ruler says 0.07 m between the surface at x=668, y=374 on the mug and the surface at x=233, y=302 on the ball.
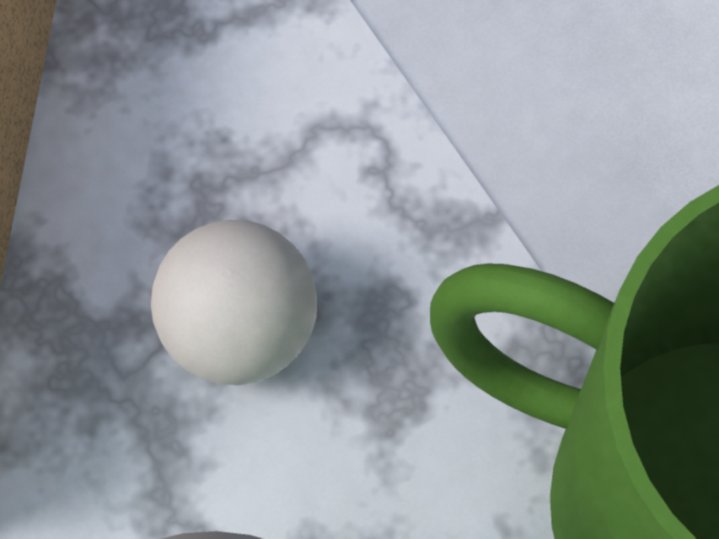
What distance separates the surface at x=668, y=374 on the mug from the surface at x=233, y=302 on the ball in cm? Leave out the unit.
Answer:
7
